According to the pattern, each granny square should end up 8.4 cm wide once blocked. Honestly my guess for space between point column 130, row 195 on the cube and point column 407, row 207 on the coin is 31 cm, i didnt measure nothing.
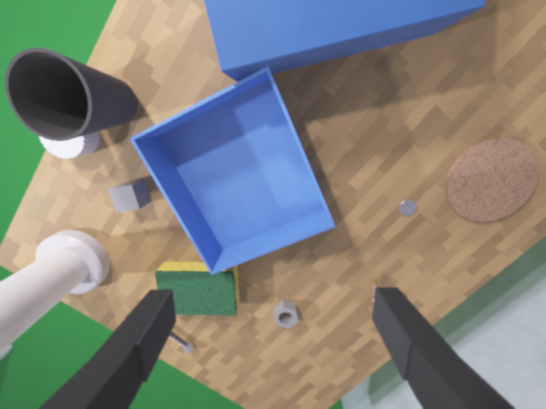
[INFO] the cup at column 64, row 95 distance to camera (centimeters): 27.3
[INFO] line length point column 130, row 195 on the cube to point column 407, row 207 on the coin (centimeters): 33.4
